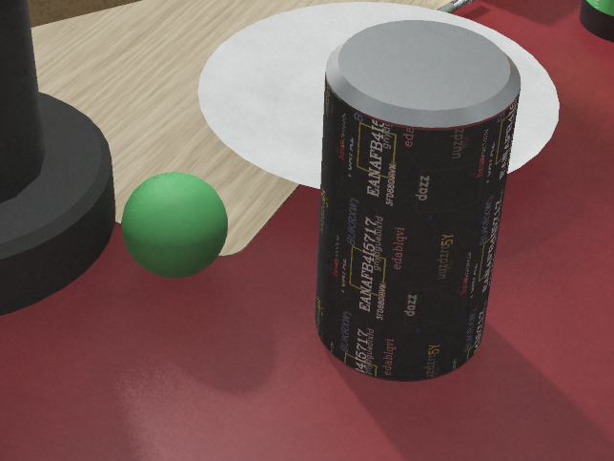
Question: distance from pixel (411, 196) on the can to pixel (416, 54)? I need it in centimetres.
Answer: 4.9 centimetres.

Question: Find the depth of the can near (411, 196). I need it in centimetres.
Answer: 42.6 centimetres.

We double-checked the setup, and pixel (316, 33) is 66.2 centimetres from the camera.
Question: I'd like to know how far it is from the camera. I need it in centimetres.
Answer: 66.2 centimetres.

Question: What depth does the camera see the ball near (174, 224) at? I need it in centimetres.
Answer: 49.9 centimetres.

